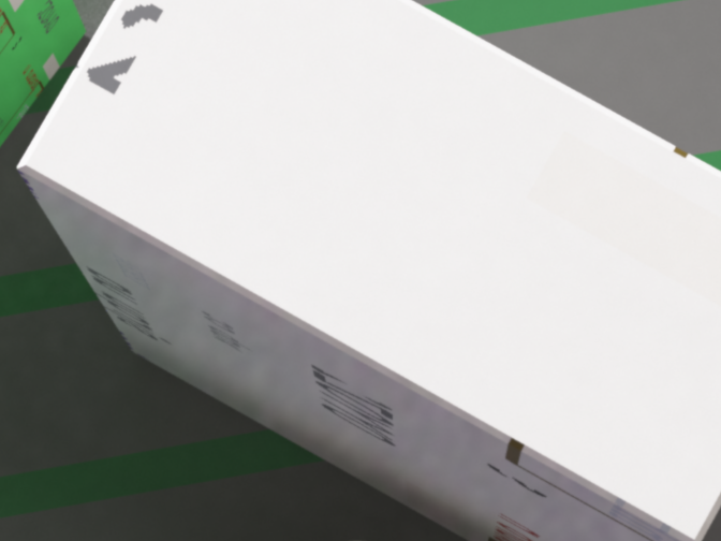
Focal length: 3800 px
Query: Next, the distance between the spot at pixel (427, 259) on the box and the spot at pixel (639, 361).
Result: The 3D distance between the spot at pixel (427, 259) on the box and the spot at pixel (639, 361) comes to 1 inch.
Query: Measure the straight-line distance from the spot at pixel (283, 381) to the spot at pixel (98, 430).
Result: As the crow flies, the spot at pixel (283, 381) to the spot at pixel (98, 430) is 3.9 inches.
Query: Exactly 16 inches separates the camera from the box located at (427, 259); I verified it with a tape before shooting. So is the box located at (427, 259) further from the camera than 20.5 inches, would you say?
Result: No
